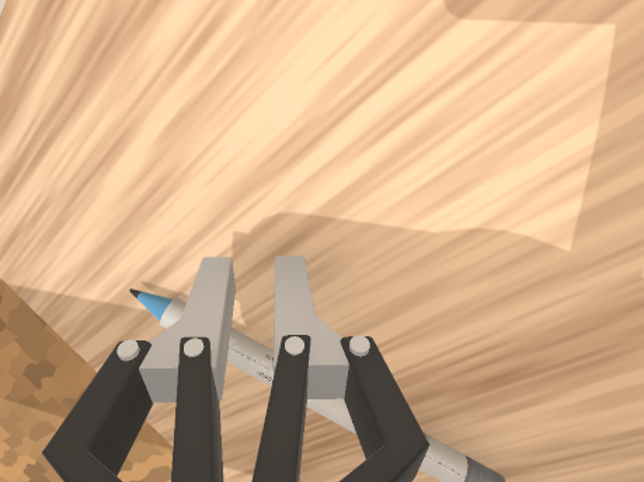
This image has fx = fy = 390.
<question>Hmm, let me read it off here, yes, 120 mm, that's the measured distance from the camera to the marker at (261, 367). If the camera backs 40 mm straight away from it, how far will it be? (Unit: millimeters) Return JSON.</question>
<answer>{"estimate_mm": 160}</answer>
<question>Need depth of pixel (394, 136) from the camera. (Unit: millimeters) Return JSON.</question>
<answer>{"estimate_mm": 88}</answer>
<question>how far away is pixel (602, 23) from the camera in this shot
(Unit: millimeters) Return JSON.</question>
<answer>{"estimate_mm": 70}</answer>
